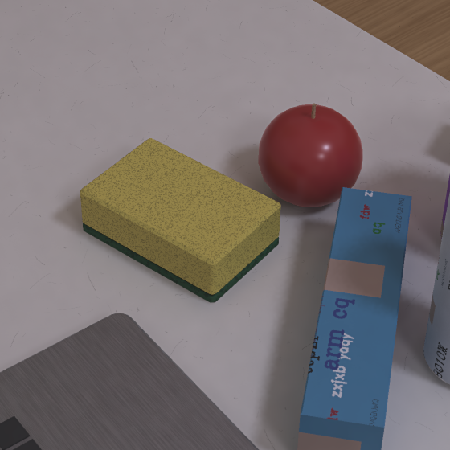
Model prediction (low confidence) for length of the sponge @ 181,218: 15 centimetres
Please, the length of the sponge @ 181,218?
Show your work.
Depth: about 79.5 cm
Edge pixels: (103, 172), (259, 261)
Apparent span = sqrt((259 - 103)^2 + (261 - 172)^2) = 180 px
Focal length: about 1280 px
Actual span = depth * apparent span / focal length = 79.5 * 180 / 1280 = 11.2 cm
